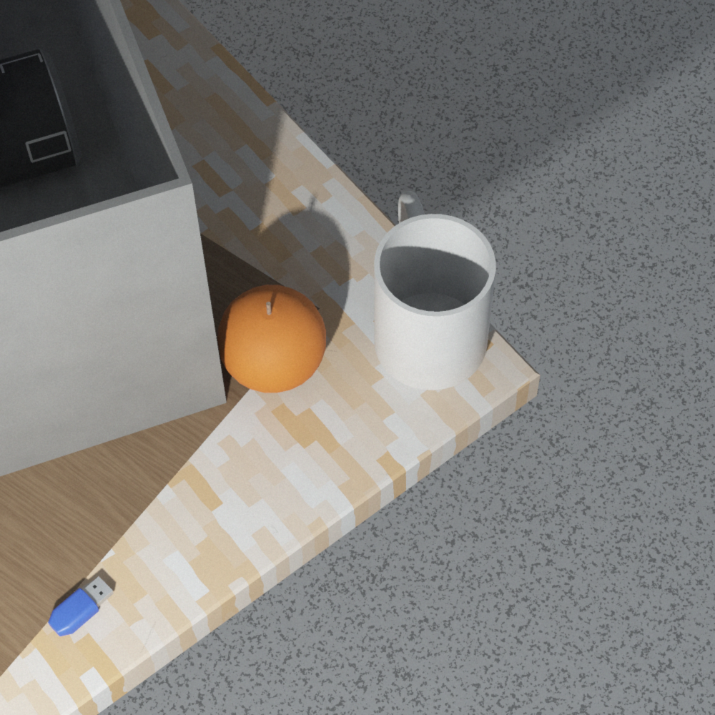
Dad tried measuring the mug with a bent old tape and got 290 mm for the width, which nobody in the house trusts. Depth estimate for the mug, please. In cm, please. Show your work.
Real size ≈ 6.6 cm
Endpoints: (374, 285), (492, 298)
Size in the image = √((492 - 374)² + (298 - 285)²) = 119 px
Focal length ≈ 1730 px
Depth = focal length · real size / size in the image = 1730 · 6.6 / 119 = 95.9 cm
